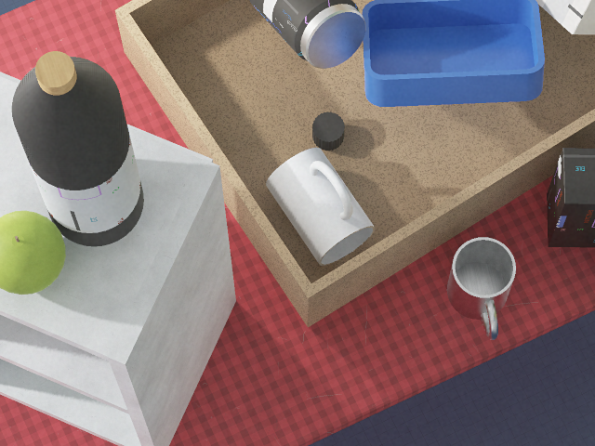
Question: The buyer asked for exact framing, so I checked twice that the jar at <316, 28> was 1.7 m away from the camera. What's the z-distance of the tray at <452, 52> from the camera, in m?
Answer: Approximately 1.77 m

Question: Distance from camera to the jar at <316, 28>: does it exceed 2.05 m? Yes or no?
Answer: No

